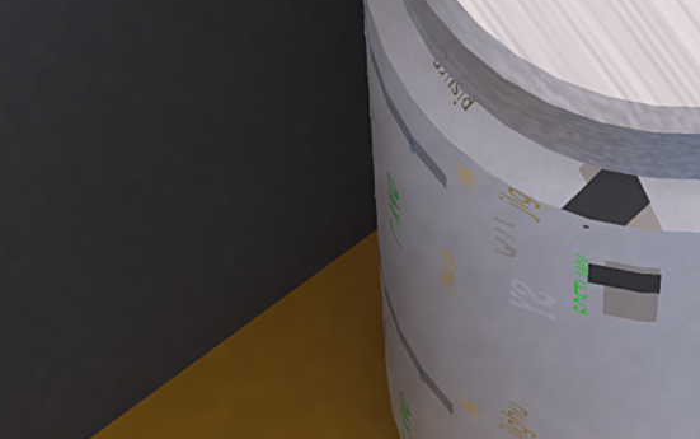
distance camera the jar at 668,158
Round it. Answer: 19 inches
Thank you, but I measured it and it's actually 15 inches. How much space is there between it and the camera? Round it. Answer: 15 inches
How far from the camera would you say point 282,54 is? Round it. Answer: 18 inches
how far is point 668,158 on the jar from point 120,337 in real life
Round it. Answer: 4 inches
